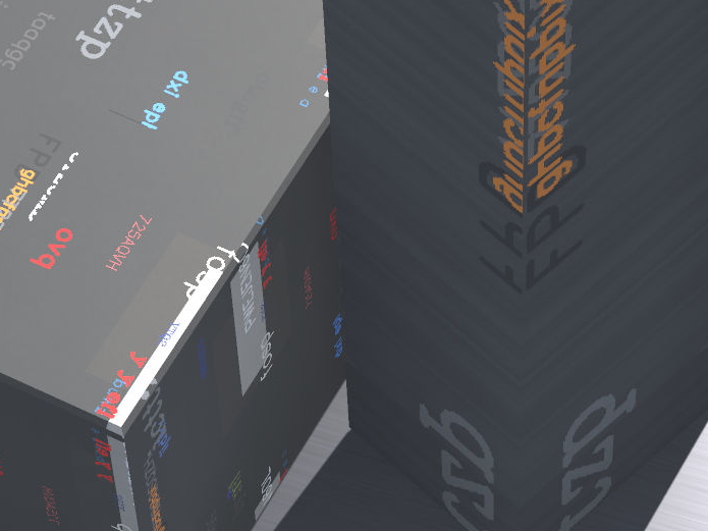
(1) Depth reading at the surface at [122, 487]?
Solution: 52.1 cm.
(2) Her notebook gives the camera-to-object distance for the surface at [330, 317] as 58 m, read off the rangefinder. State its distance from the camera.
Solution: I think there's been a mix-up: it looks like 57.5 cm, not 58 m.
